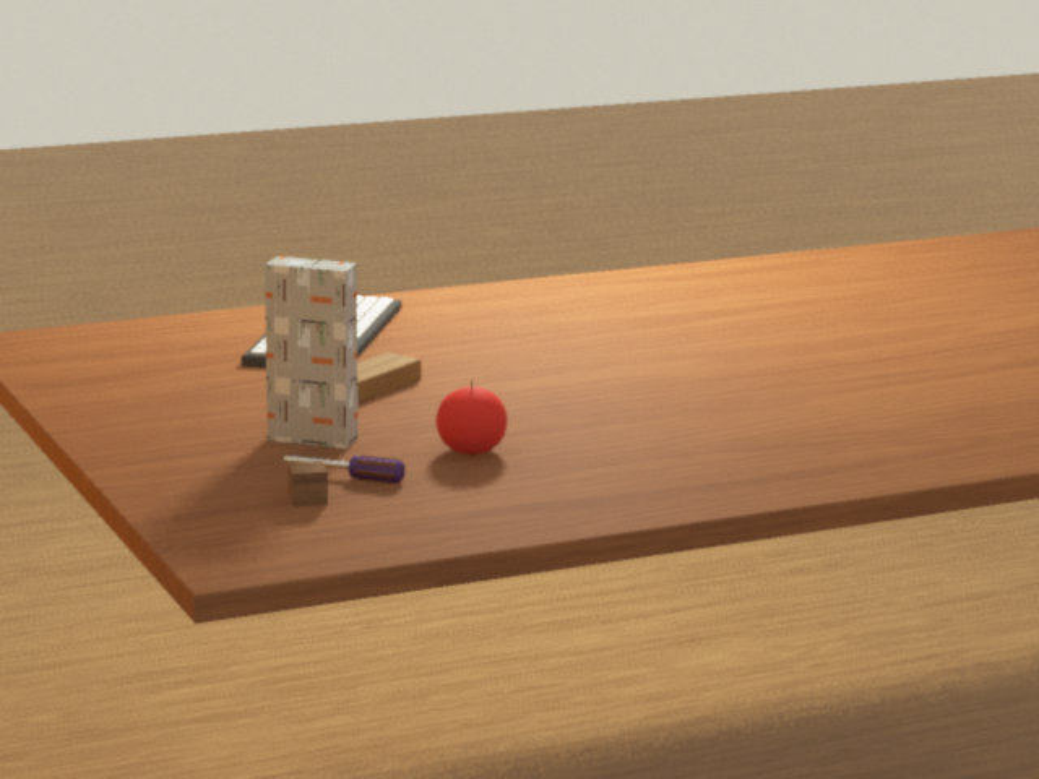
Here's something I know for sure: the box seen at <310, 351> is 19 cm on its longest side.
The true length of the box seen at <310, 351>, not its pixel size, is 19 cm.
